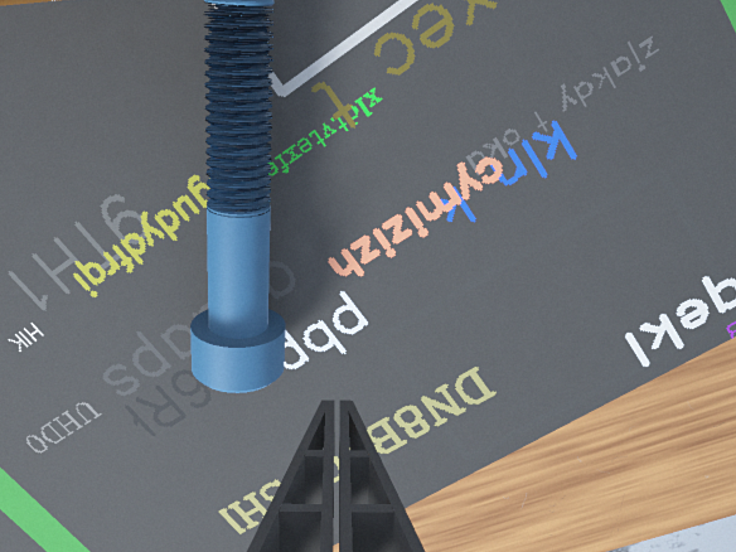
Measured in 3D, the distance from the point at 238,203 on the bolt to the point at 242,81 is 4 cm.
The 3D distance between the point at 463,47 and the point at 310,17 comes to 5 cm.
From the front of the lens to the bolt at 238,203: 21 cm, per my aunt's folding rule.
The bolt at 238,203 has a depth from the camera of 21 cm.
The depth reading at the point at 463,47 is 21 cm.
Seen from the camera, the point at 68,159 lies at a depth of 23 cm.
